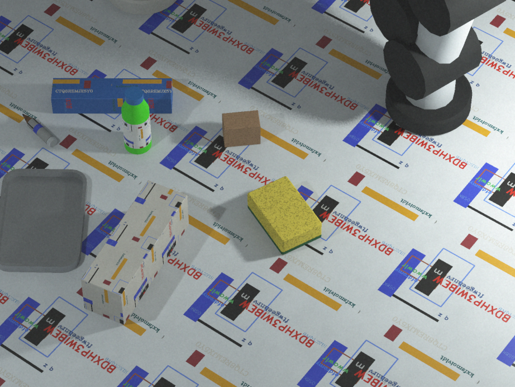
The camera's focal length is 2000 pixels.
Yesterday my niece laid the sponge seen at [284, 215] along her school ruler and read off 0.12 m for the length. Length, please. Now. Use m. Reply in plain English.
Along its longest axis, the sponge seen at [284, 215] measures 0.12 m.

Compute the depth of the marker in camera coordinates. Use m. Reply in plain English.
In camera coordinates, the marker has a depth of 3.4 m.

